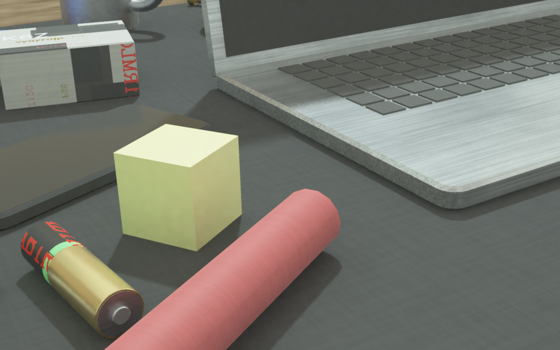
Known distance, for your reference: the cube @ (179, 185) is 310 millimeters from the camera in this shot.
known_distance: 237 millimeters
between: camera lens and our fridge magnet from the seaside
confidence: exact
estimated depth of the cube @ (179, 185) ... 310 millimeters.
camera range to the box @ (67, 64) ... 488 millimeters.
